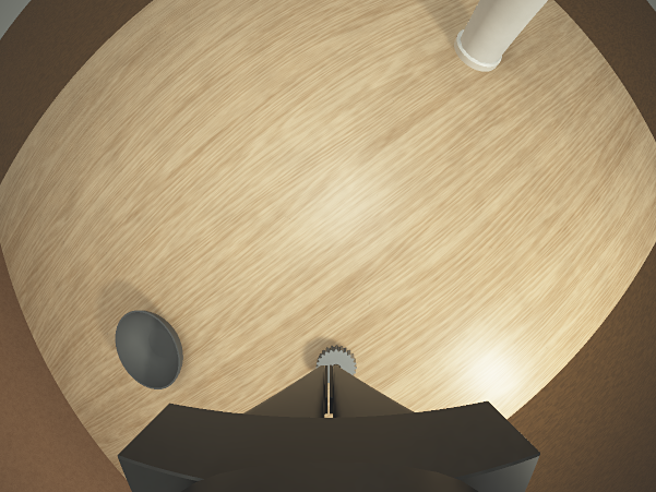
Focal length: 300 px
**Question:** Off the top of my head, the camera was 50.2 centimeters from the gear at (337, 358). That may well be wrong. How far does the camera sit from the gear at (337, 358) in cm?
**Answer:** 41.6 centimeters.

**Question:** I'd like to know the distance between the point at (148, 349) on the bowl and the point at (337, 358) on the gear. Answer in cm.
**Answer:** 33.5 centimeters.

